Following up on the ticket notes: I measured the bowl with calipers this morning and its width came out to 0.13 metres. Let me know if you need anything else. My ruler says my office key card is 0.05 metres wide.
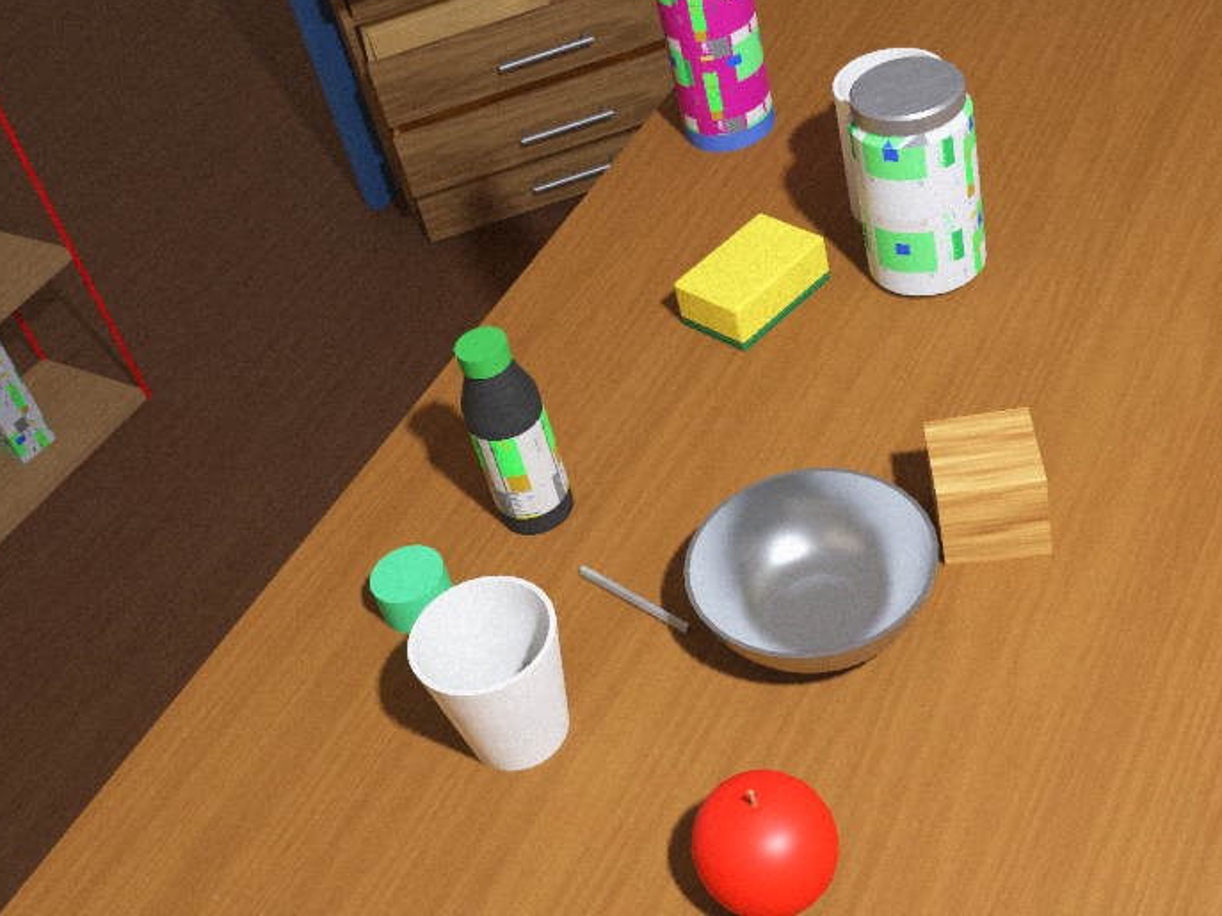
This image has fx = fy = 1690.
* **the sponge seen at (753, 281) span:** 0.09 metres.
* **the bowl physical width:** 0.13 metres.
